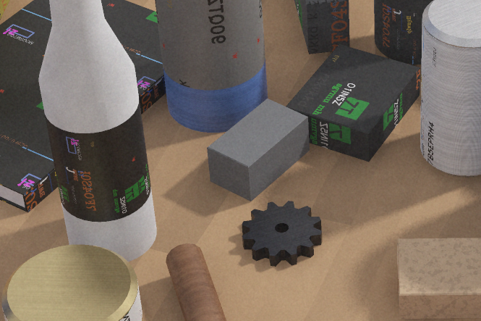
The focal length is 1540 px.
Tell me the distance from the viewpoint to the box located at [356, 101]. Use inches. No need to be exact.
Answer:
That's 44 inches.
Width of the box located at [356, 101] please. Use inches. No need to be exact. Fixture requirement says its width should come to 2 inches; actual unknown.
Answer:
Somewhere near 3 inches.
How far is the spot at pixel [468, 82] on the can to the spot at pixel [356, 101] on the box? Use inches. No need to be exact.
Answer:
I get 4 inches.
